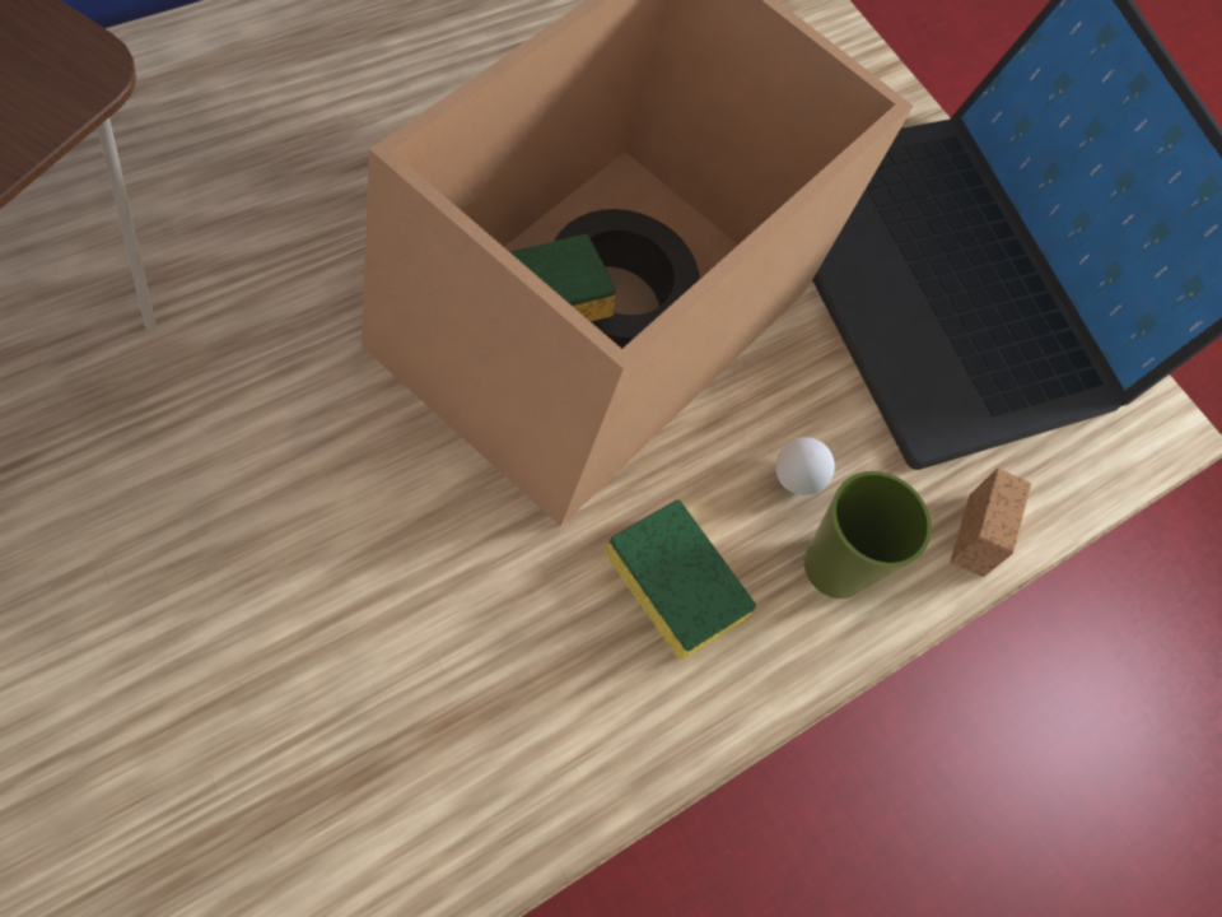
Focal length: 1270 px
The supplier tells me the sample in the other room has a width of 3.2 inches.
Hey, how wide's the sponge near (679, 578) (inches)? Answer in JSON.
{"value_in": 2.6}
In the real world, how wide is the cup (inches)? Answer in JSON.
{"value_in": 3.7}
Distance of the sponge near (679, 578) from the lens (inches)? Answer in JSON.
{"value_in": 34.2}
